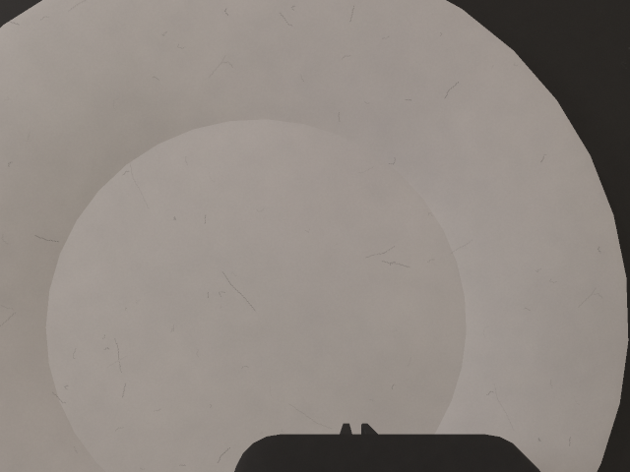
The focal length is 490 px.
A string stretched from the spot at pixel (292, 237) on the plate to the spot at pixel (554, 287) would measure 4 in.
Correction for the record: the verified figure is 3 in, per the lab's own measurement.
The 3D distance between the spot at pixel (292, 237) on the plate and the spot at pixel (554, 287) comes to 3 in.
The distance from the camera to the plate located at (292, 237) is 6 in.
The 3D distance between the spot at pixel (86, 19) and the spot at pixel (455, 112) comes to 4 in.
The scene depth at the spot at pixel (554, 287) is 6 in.
